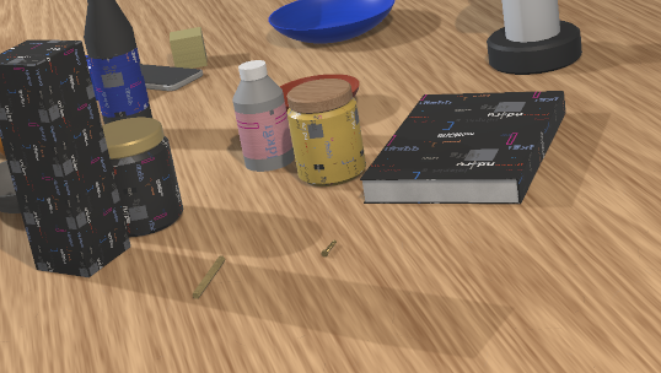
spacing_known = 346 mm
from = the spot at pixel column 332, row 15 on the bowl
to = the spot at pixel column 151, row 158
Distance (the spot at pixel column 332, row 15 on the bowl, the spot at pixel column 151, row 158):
346 mm
